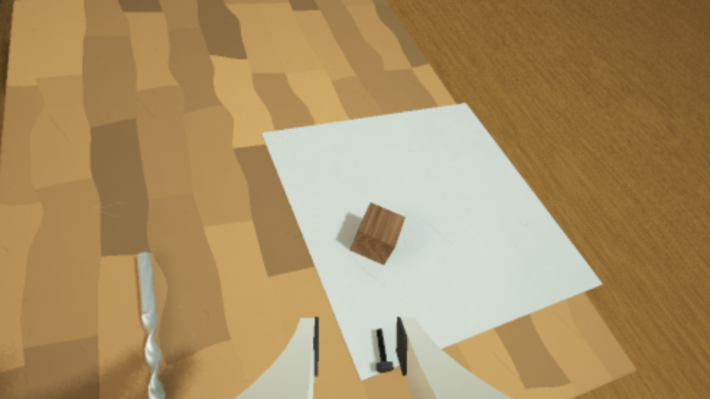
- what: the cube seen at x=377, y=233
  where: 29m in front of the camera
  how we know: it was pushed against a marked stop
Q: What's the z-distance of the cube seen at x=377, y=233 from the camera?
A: I think there's been a mix-up: it looks like 0.401m, not 29m.
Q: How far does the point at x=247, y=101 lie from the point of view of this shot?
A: Approx. 0.514m.
